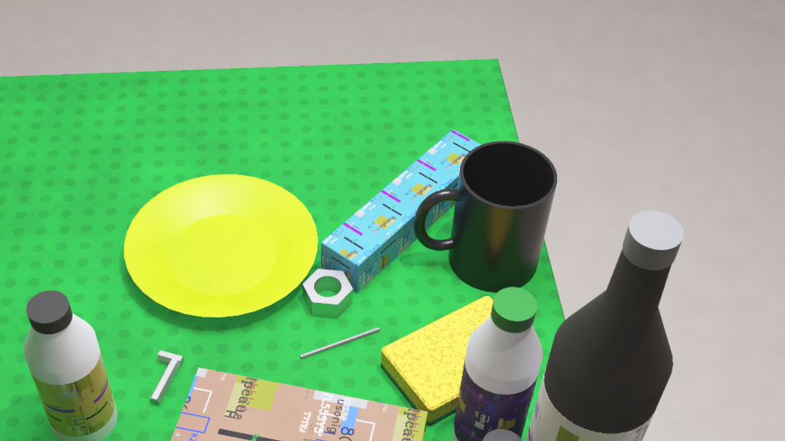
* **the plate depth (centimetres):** 97
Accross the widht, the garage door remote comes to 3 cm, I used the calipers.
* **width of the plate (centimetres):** 17
